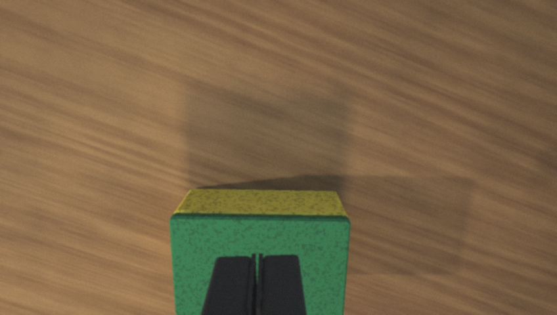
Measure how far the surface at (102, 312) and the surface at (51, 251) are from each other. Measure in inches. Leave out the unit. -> 2
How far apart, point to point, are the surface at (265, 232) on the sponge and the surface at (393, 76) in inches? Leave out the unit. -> 4.2
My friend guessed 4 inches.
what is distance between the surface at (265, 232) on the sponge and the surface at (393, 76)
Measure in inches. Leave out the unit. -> 4.2
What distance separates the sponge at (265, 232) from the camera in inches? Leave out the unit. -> 6.6
